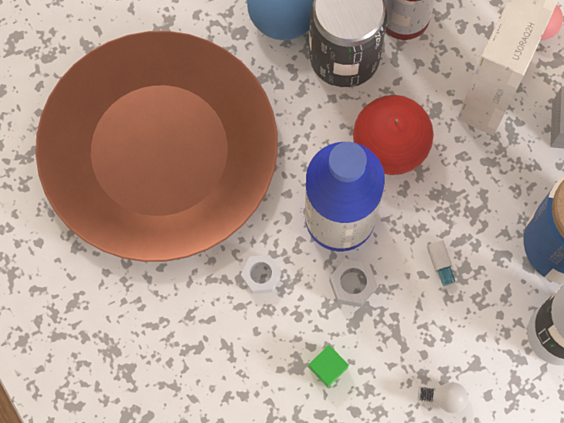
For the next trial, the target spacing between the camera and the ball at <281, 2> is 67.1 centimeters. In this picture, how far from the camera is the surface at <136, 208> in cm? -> The depth of the surface at <136, 208> is 118.4 centimeters.
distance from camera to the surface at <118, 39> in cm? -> The range from the camera to the surface at <118, 39> is 120.4 centimeters.
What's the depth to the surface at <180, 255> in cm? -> The distance between the lens and the surface at <180, 255> is 115.2 centimeters.
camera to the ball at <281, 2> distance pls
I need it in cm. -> The distance between the lens and the ball at <281, 2> is 116.4 centimeters.
